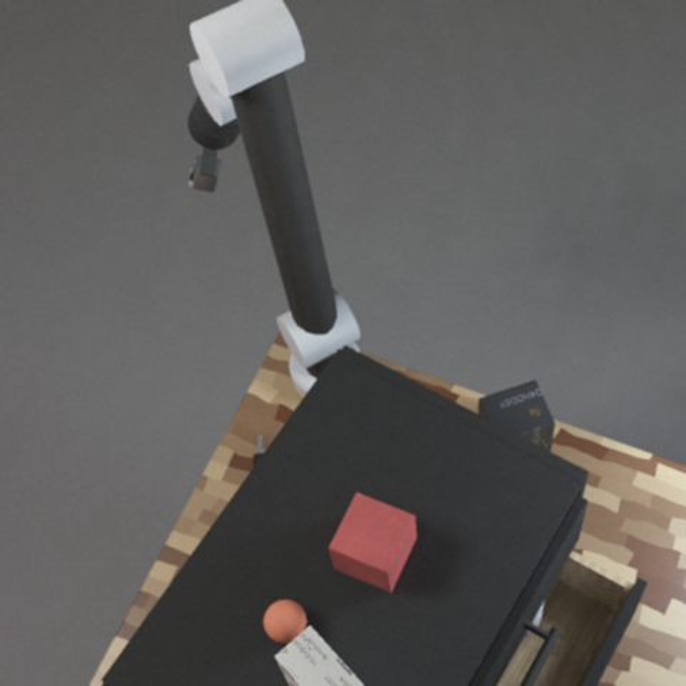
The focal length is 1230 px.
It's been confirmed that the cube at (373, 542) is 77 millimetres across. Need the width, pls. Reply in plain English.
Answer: Using the given value, 77 millimetres.
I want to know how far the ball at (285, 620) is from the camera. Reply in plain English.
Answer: 1259 millimetres from the camera.
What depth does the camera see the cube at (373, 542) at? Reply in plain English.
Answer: 1274 millimetres from the camera.
